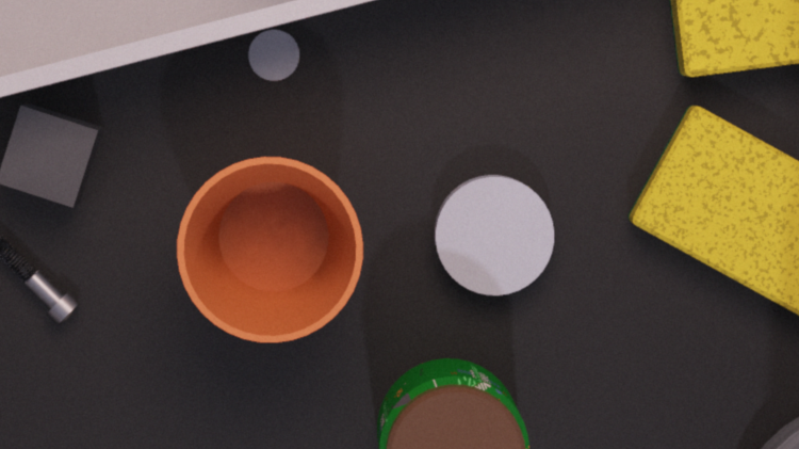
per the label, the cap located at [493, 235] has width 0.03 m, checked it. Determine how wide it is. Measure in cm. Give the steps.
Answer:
Actual span ≈ 3.0 cm (from the question)
So the width is 3.0 cm.
